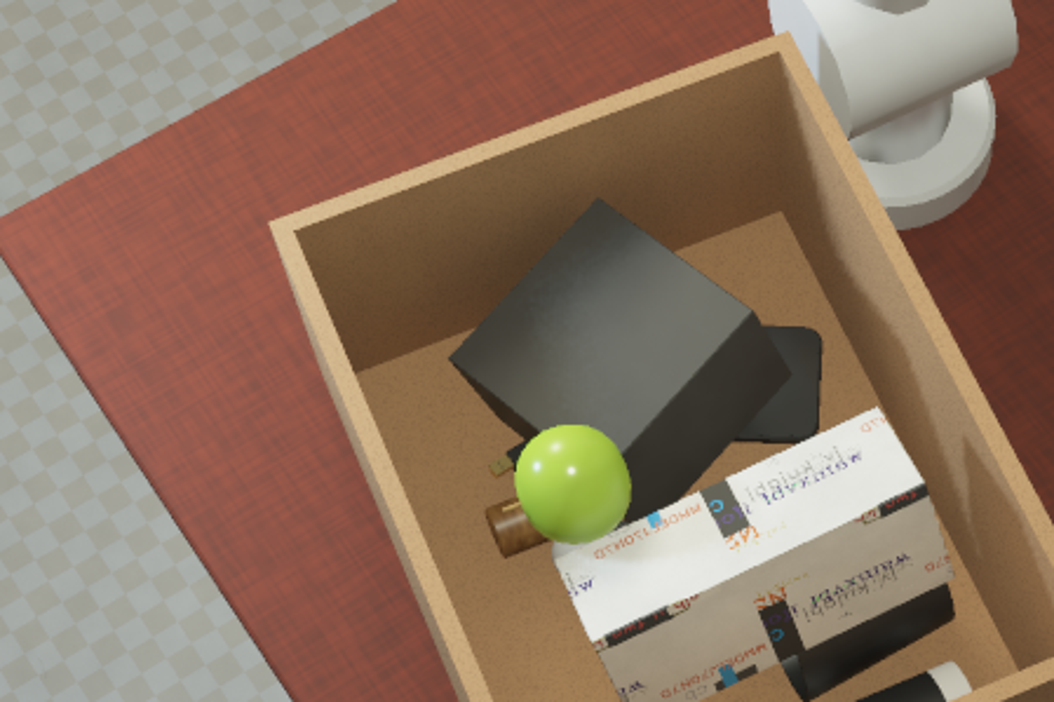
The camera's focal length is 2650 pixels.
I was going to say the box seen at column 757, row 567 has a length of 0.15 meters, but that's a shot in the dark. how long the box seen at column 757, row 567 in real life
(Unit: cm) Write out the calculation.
Distance from the camera ≈ 133.1 cm
Edges: (595, 645), (926, 488)
Size in the image = √((926 − 595)² + (645 − 488)²) = 366 px
Actual size = distance from the camera × size in the image ÷ focal length = 133.1 × 366 ÷ 2650 = 18.4 cm
